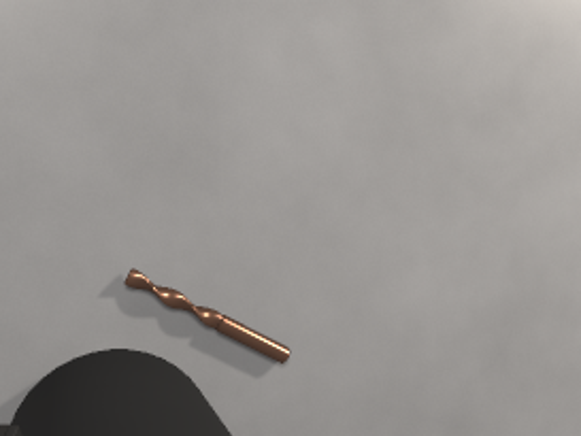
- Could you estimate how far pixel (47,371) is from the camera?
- Approx. 23.2 centimeters
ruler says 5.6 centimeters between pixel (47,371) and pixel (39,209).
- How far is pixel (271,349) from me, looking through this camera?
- Approx. 25.1 centimeters
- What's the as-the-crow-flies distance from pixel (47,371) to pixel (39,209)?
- 5.6 centimeters
